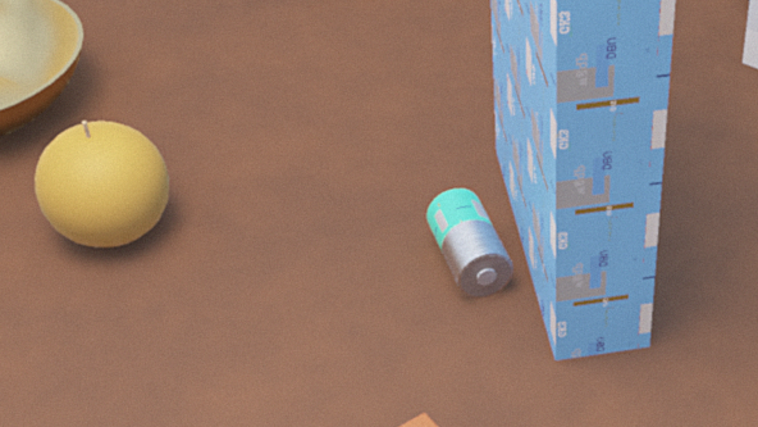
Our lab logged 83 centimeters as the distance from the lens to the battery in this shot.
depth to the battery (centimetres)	83
